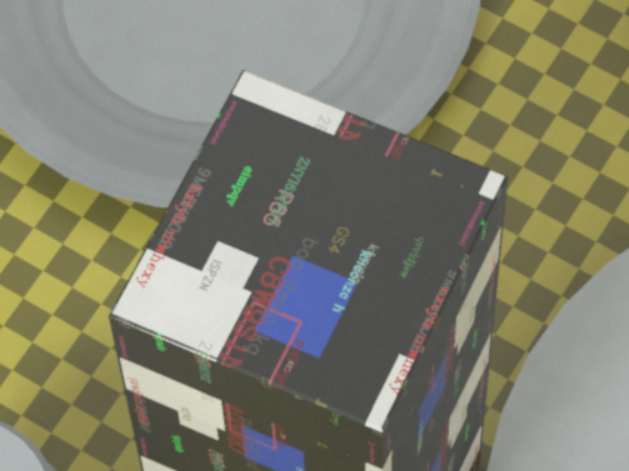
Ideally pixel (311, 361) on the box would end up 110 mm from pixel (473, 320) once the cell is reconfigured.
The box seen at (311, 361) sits 662 mm from the camera.
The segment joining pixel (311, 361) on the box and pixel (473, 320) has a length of 77 mm.
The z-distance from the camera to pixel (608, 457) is 856 mm.
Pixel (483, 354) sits 771 mm from the camera.
